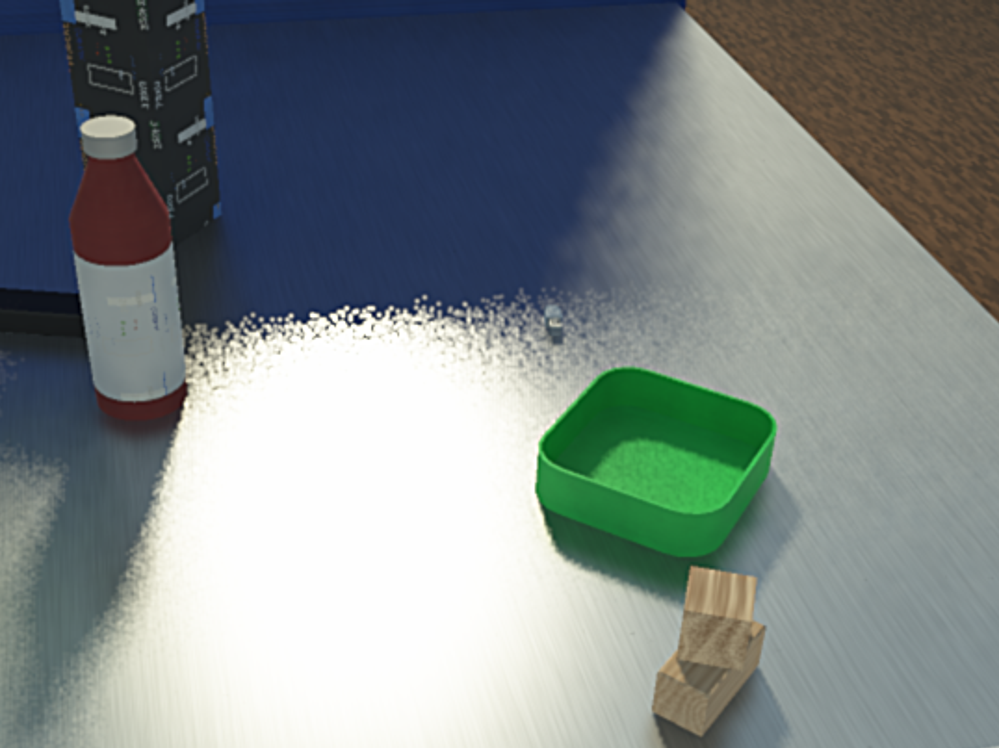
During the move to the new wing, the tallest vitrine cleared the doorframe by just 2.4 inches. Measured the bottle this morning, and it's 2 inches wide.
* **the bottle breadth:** 2 inches
